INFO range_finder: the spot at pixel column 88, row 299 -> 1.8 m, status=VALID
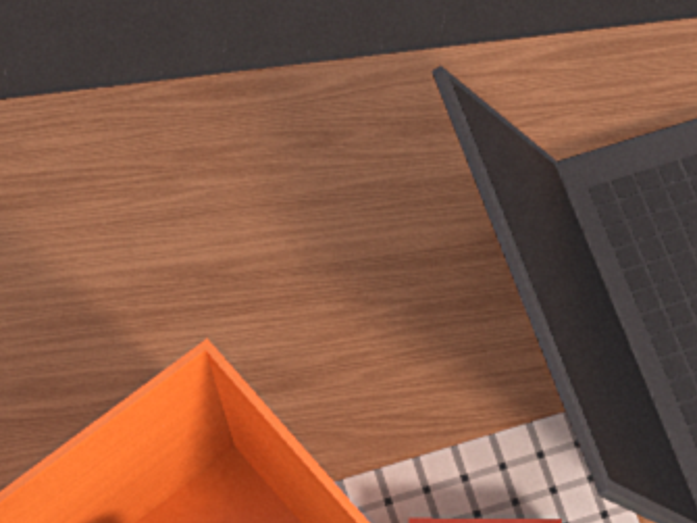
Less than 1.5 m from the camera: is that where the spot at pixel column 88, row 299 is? No
